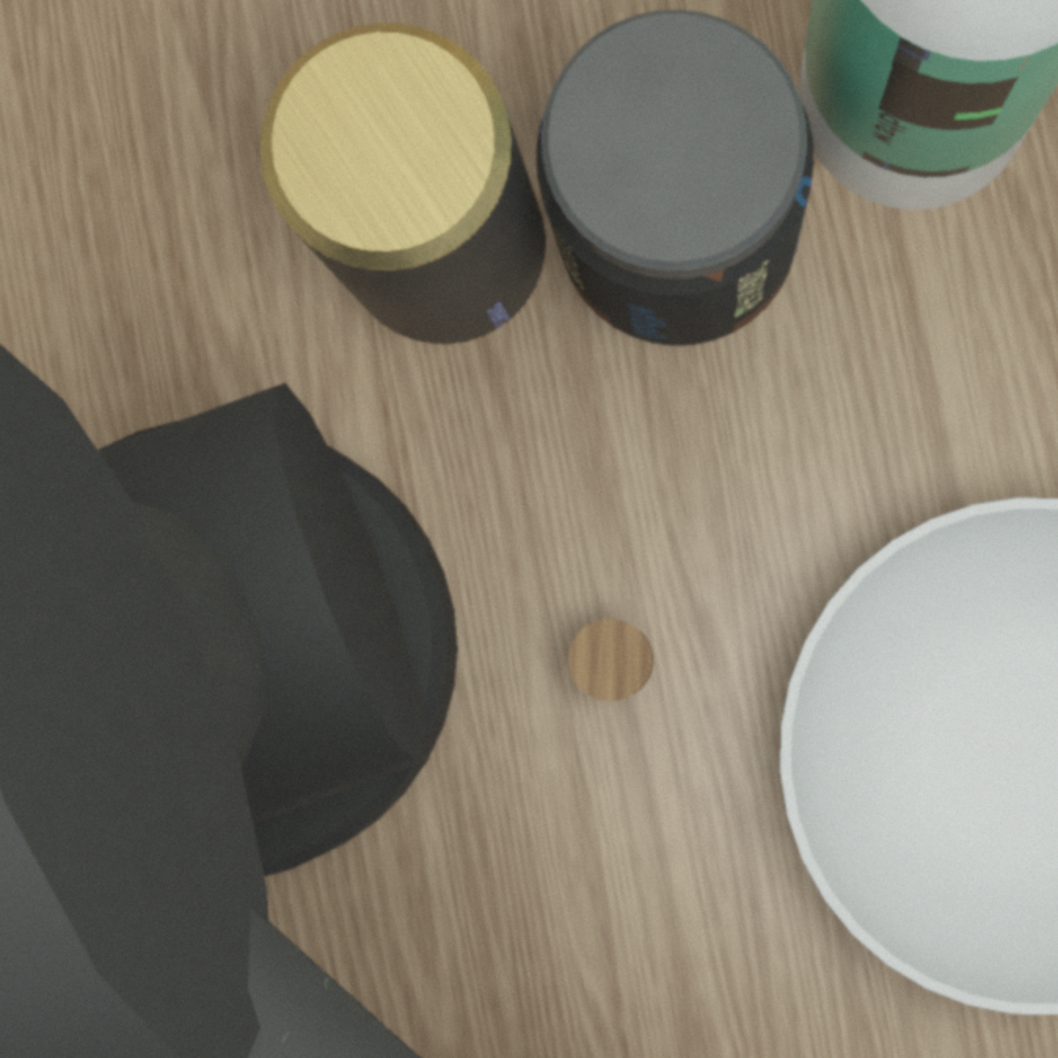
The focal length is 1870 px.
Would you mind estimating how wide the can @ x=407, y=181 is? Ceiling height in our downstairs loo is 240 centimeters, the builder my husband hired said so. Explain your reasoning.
Depth ≈ 48.8 cm
Edges: (290, 226), (517, 147)
Apparent size = √((517 − 290)² + (226 − 147)²) = 240 px
Physical size = depth × apparent size ÷ focal length = 48.8 × 240 ÷ 1870 = 6.3 cm
